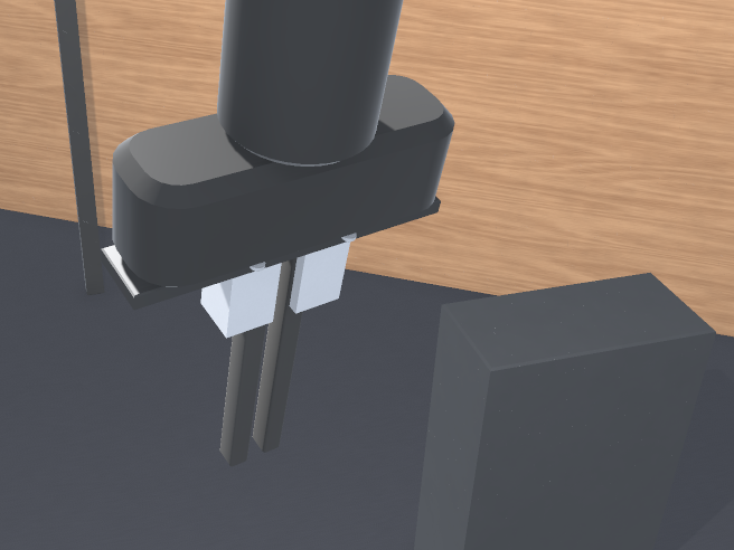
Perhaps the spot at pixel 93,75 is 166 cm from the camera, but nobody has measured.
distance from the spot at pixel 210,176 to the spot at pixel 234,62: 3.1 cm
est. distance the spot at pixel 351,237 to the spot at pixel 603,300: 153.3 cm
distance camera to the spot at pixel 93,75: 289.1 cm
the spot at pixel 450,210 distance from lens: 284.1 cm
